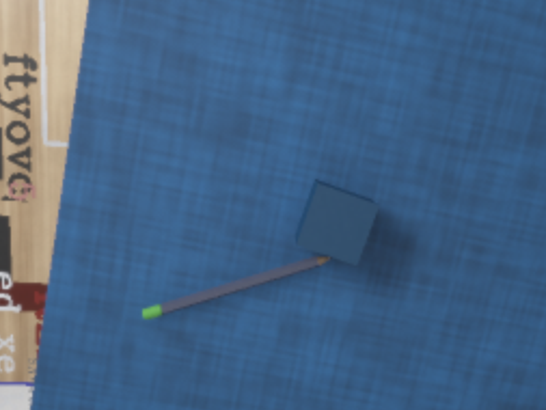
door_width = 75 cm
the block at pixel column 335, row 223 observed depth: 37.8 cm
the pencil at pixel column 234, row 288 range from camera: 41.6 cm
